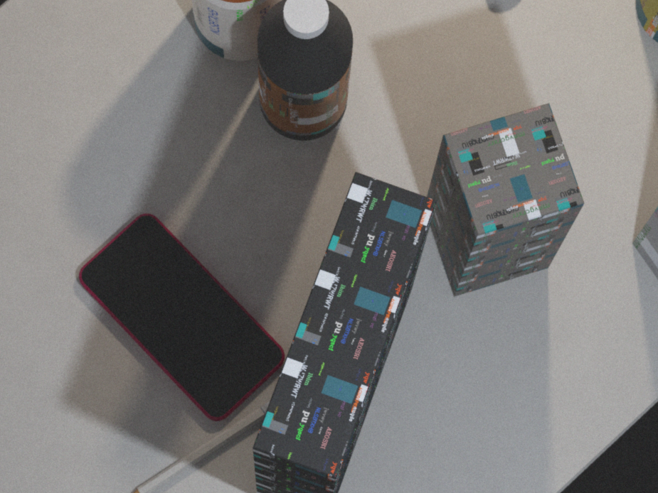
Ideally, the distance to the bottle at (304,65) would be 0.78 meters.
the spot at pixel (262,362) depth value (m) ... 1.64
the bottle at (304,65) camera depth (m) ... 1.53
